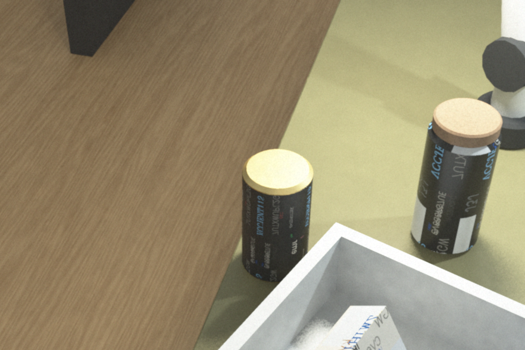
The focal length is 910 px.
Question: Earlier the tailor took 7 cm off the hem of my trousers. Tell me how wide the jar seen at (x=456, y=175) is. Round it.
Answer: around 7 cm

